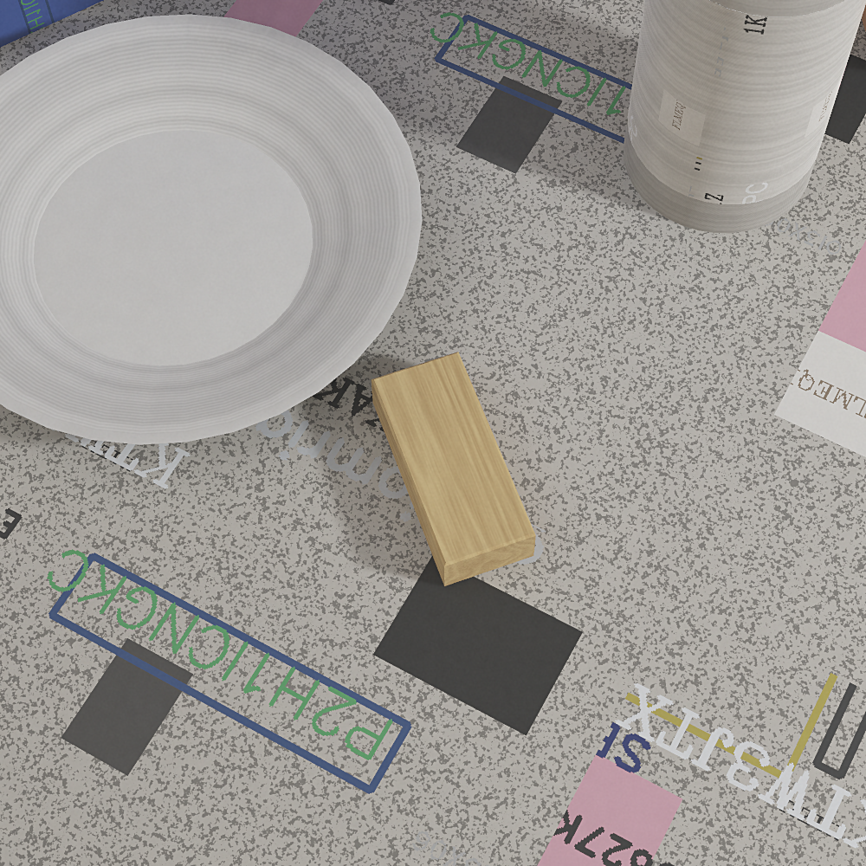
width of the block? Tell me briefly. The block measures 0.027 m across.
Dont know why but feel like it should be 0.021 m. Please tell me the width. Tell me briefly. The physical width of the block comes out to 0.027 m.
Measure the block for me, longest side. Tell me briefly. The overall length of the block works out to 0.06 m.
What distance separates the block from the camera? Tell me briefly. The depth of the block is 0.459 m.
